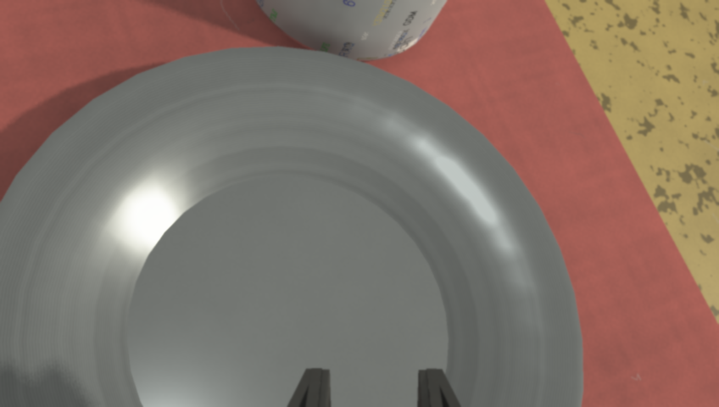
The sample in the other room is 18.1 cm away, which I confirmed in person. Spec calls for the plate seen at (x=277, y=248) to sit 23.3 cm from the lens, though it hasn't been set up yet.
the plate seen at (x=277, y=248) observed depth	19 cm
